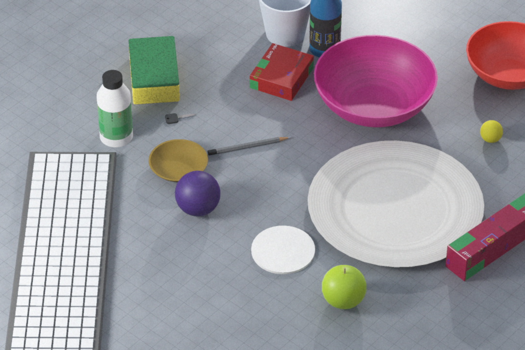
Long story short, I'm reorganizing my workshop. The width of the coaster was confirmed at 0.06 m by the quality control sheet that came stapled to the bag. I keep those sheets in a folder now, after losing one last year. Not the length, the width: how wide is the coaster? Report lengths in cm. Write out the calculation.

Actual span ≈ 6.0 cm (from the question)
No estimate is needed, so the answer is 6.0 cm.
